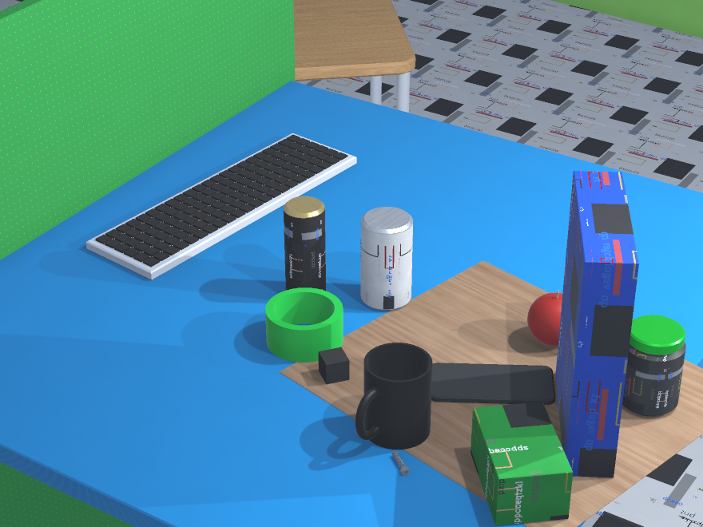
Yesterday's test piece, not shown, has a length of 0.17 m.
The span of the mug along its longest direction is 0.12 m.
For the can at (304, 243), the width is 0.05 m.
